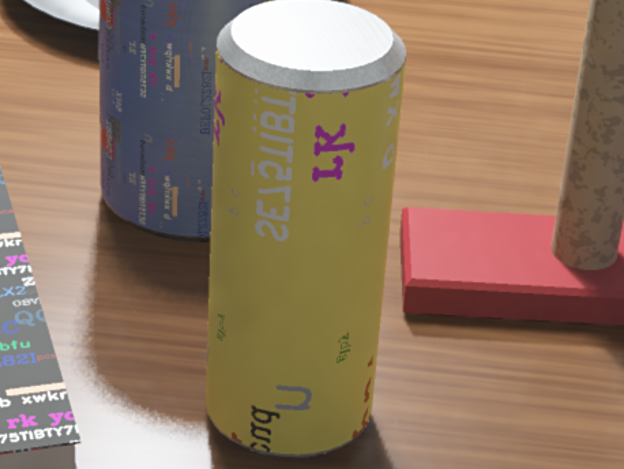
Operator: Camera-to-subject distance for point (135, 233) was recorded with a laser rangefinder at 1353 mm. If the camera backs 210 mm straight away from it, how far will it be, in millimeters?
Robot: 1563
